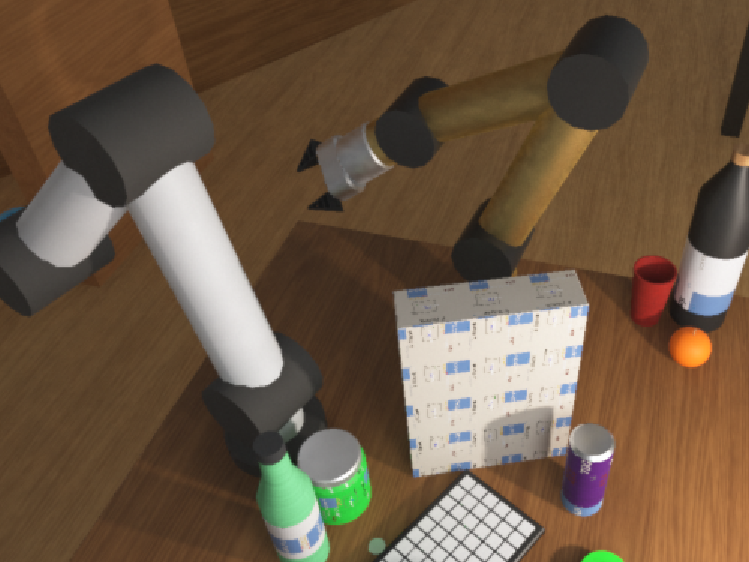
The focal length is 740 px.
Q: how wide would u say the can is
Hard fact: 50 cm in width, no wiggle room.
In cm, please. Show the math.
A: 50 cm can't be right, so I'll go by the picture.
Depth ~ 87.5 cm
Edge pixels: (565, 464), (607, 474)
Size in pixels = sqrt((607 - 565)**2 + (474 - 464)**2) = 43 px
Physical size = depth * size in pixels / focal length = 87.5 * 43 / 740 = 5.1 cm
